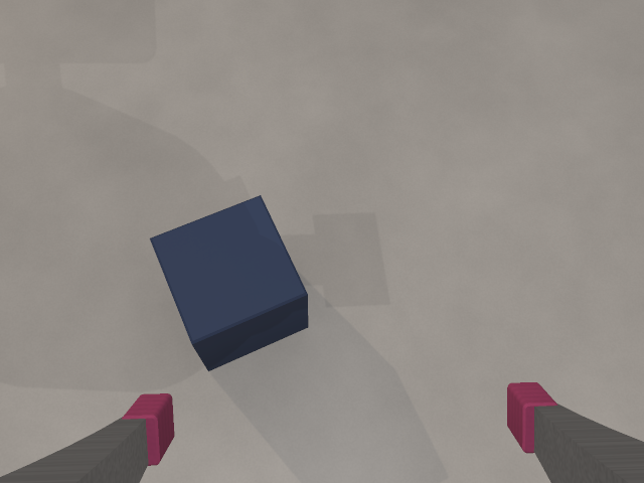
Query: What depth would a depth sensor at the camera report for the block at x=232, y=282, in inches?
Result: 9.3
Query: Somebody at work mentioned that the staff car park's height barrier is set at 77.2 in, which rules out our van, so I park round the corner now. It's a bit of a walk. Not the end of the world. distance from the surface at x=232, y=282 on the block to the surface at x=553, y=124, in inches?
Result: 6.9
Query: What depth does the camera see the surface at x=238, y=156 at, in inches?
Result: 12
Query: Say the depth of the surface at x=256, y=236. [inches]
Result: 9.6
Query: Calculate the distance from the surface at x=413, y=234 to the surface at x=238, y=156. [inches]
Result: 3.3
